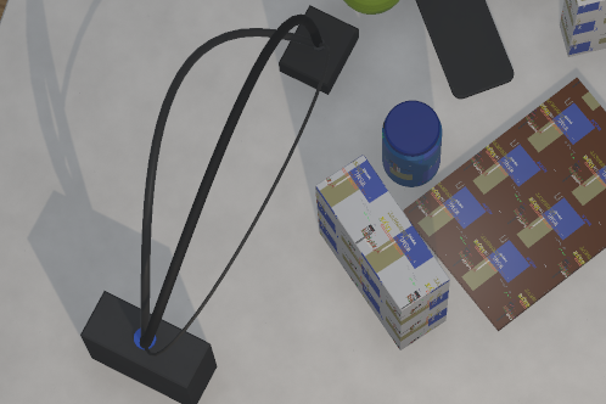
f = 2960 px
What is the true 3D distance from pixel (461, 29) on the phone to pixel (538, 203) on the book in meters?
0.22 m
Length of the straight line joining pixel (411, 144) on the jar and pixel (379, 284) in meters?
0.17 m
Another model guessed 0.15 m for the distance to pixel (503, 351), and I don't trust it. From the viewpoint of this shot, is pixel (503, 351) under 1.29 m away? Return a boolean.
False
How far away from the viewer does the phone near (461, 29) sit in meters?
3.31 m
